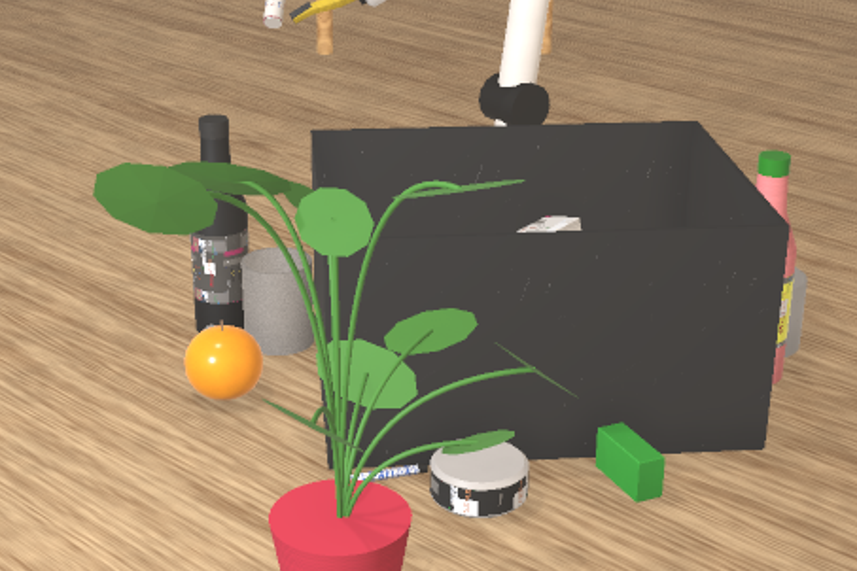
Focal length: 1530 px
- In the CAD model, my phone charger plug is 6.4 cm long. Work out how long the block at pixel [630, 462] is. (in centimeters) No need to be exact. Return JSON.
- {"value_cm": 7}
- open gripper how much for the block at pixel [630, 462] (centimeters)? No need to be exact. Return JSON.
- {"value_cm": 4}
